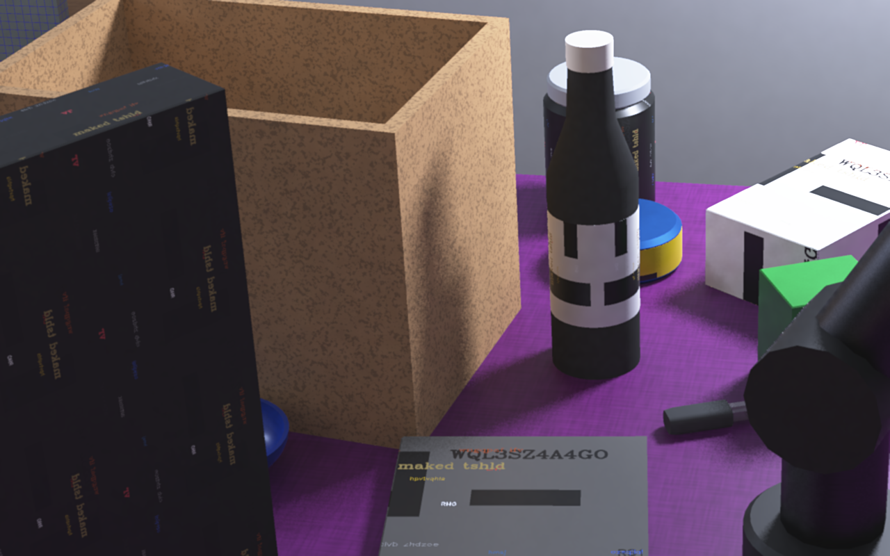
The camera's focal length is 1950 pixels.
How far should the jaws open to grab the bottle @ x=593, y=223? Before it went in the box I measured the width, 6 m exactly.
About 6 cm, going by the photo. Is 6 m a typo?
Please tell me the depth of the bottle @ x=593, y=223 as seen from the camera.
125 cm
